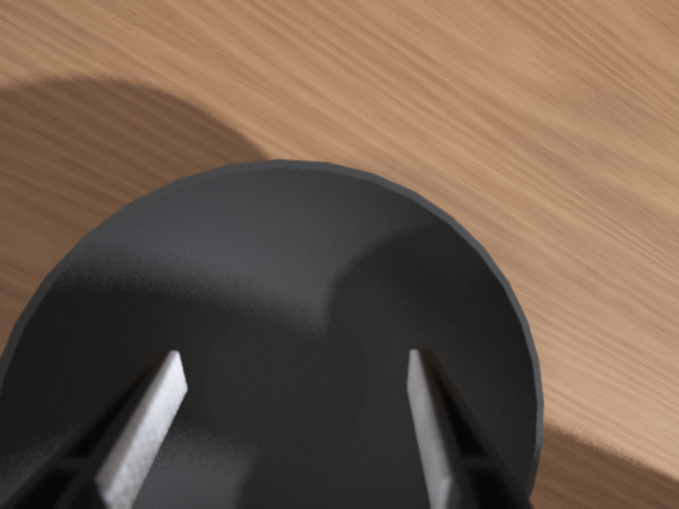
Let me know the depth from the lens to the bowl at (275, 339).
~0.194m
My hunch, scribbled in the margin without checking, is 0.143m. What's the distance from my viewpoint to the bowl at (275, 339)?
~0.194m
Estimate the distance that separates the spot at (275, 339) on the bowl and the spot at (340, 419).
~0.054m
